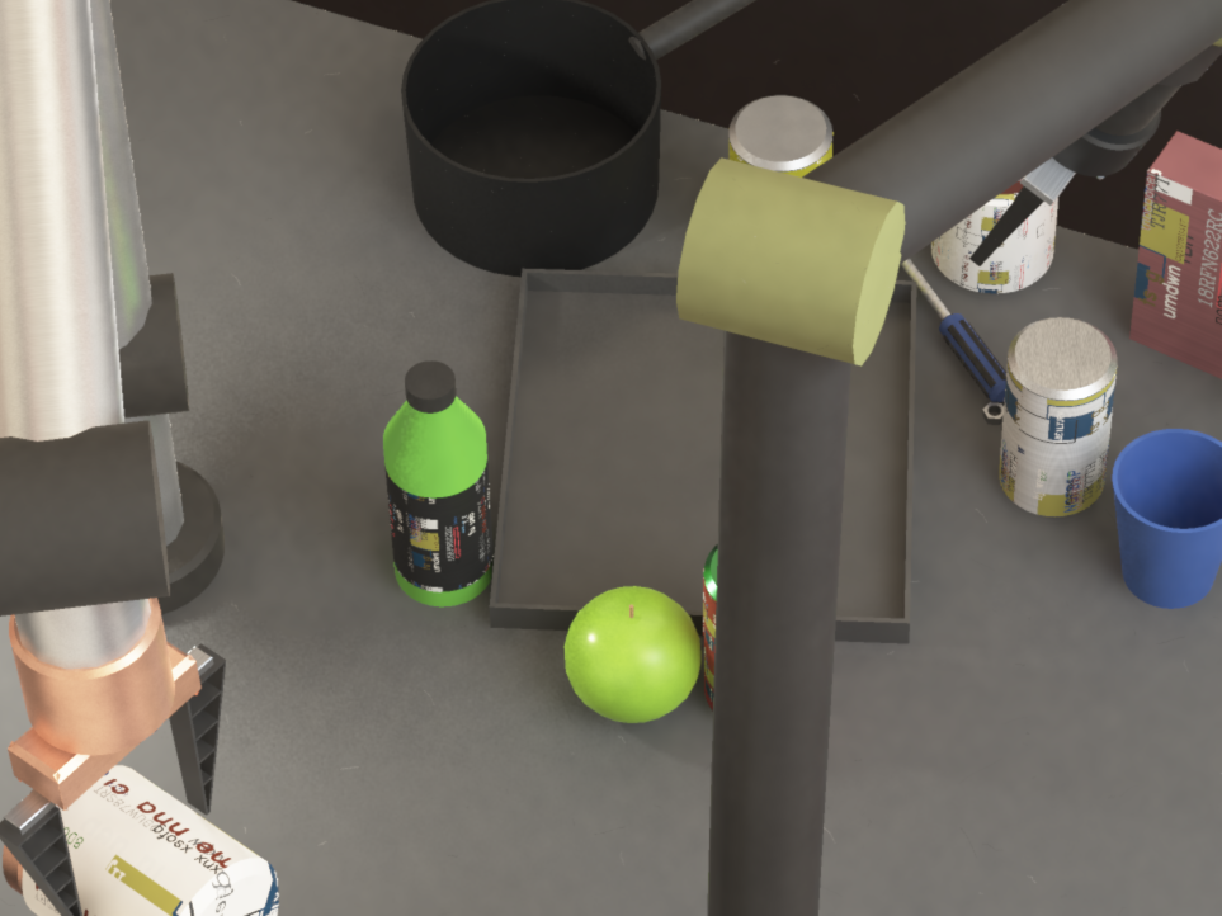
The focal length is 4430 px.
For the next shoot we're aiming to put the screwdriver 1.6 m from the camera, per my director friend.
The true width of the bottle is 0.06 m.
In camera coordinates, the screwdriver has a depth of 2.84 m.
